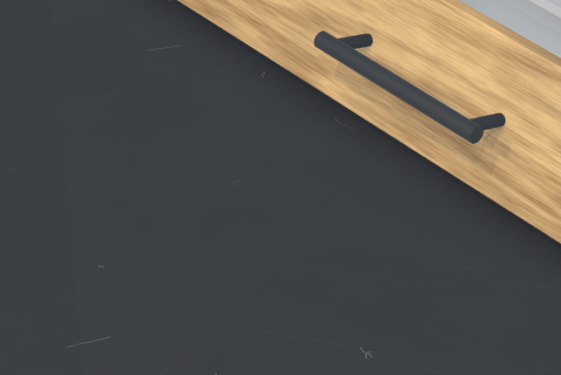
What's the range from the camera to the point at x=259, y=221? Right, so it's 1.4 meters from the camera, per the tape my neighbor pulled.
The answer is 1.4 meters.
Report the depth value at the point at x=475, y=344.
That's 1.32 meters.
